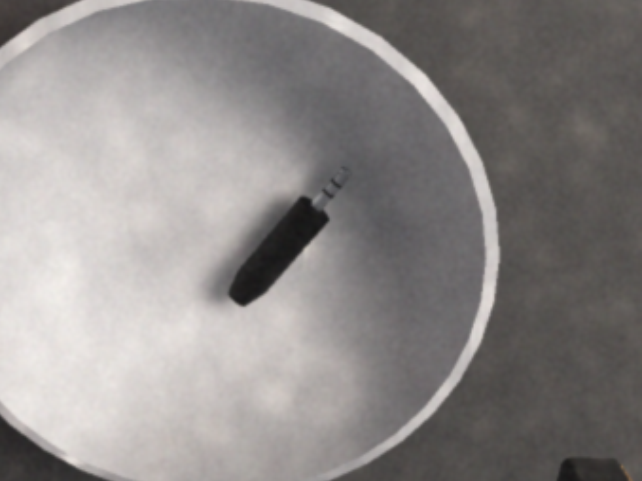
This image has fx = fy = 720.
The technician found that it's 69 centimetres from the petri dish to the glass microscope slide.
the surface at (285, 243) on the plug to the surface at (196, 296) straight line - 3.8 centimetres.
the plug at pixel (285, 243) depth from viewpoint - 19.5 centimetres.
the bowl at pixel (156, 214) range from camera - 20.4 centimetres.
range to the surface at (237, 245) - 20.9 centimetres.
